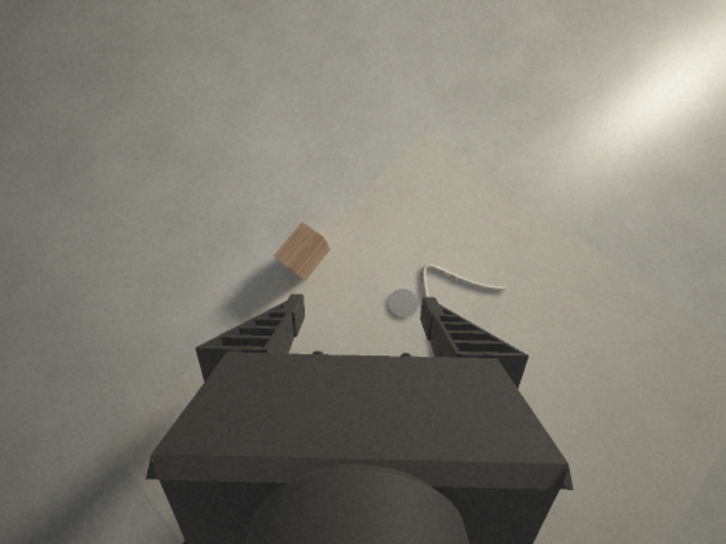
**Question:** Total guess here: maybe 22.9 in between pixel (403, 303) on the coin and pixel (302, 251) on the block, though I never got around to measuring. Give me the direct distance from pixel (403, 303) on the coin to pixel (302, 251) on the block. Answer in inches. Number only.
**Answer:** 3.7

